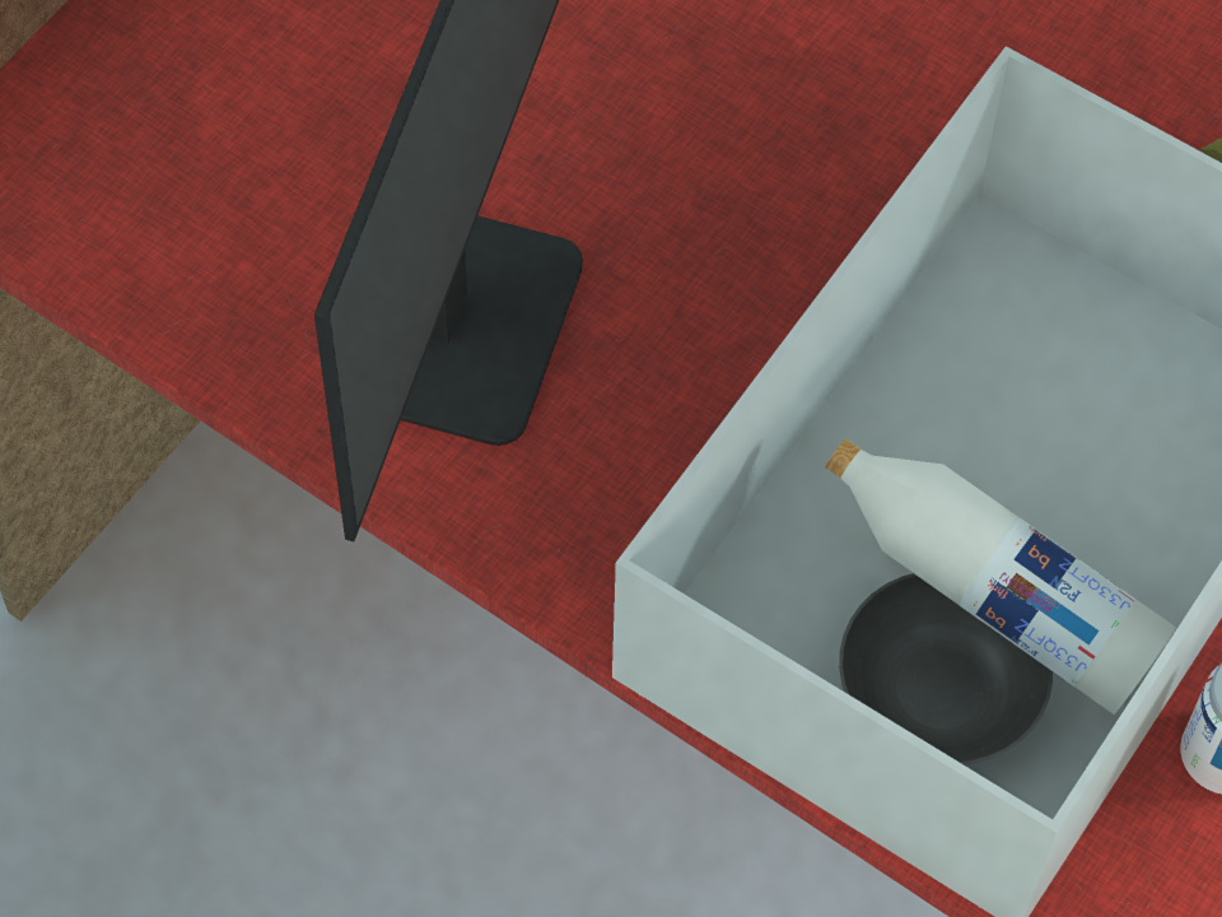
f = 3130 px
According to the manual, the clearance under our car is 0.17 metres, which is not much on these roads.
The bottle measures 0.09 metres across.
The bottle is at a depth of 2.54 metres.
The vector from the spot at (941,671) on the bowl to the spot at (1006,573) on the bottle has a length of 0.14 metres.
